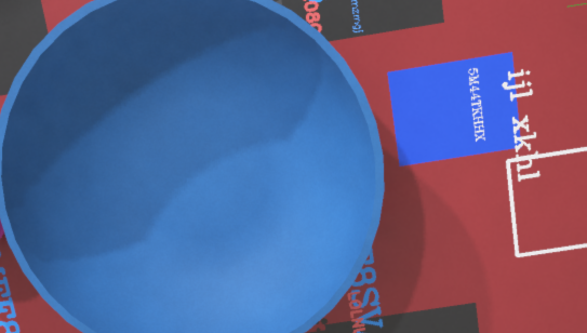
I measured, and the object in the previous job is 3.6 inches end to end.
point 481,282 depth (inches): 10.2
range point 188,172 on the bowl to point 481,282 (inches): 5.1
